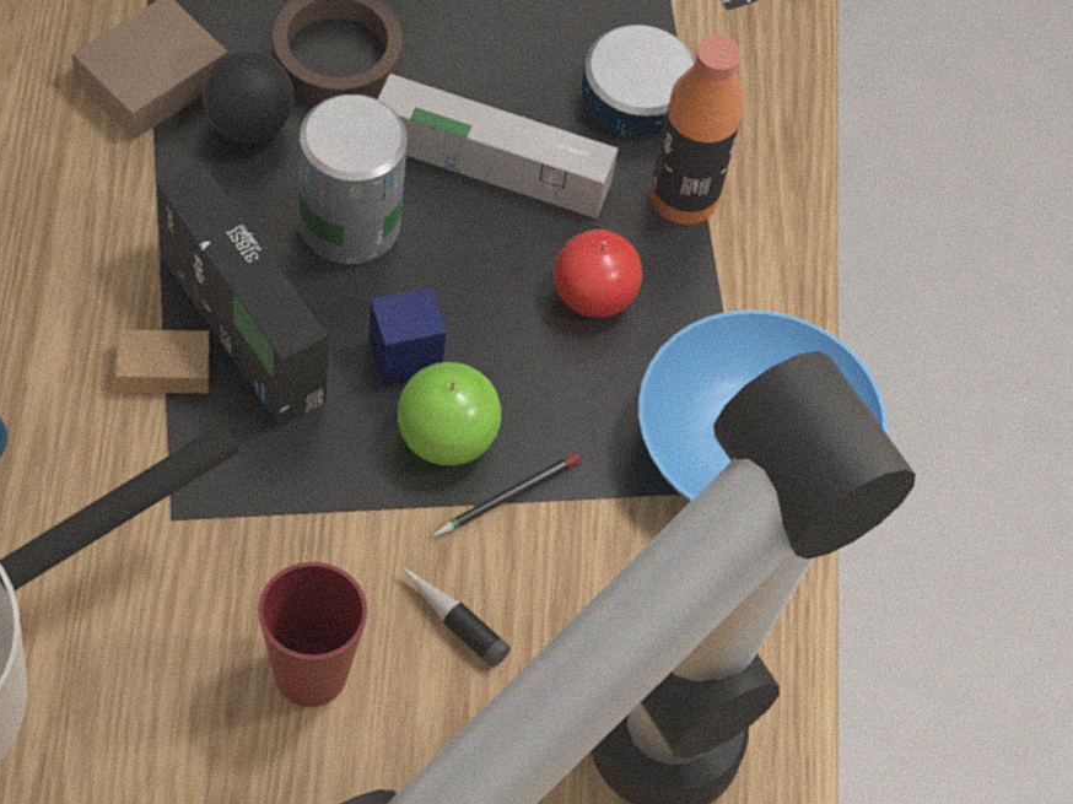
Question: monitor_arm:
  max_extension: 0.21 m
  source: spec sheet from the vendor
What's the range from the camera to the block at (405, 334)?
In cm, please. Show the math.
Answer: Real size ≈ 5.4 cm
Edges: (370, 344), (444, 328)
Apparent size = √((444 - 370)² + (344 - 328)²) = 76 px
Focal length ≈ 2580 px
Depth = focal length · real size / apparent size = 2580 · 5.4 / 76 = 183.3 cm
